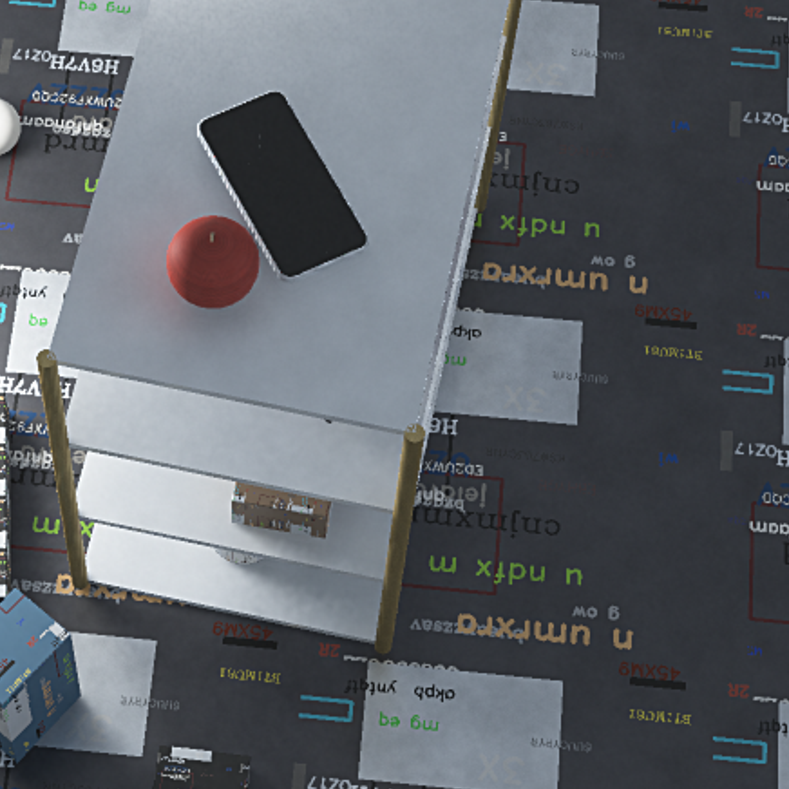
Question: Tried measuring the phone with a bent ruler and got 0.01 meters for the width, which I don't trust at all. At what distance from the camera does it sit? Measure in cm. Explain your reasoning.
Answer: Actual span ≈ 7.6 cm
Endpoints: (241, 209), (324, 162)
Apparent span = √((324 - 241)² + (209 - 162)²) = 95 px
Focal length ≈ 2490 px
Depth = focal length × actual span / apparent span = 2490 × 7.6 / 95 = 199.2 cm
